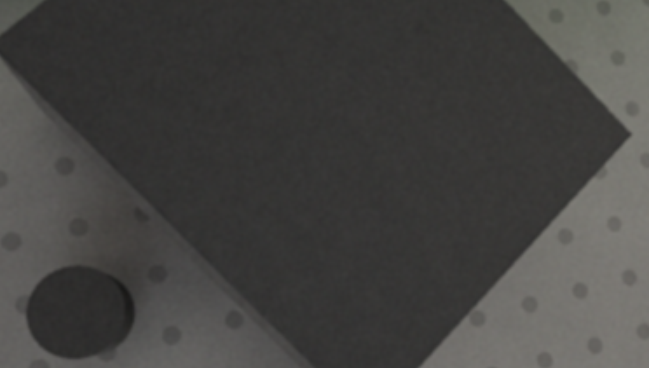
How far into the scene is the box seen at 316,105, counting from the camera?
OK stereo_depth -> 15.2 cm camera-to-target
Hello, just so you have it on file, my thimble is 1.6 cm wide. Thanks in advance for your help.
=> It's 15.2 cm away.
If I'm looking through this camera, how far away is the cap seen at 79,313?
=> The camera is 16.2 cm from the cap seen at 79,313.
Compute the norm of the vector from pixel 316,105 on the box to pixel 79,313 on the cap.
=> It comes to 7.1 cm.
